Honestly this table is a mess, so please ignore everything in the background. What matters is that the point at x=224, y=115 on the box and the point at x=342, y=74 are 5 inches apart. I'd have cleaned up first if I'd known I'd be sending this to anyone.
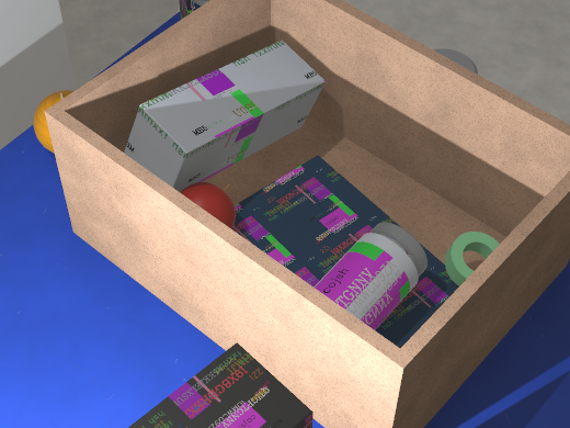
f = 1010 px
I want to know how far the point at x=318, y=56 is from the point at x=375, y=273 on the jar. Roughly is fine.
9 inches
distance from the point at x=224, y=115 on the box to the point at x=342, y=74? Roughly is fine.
5 inches
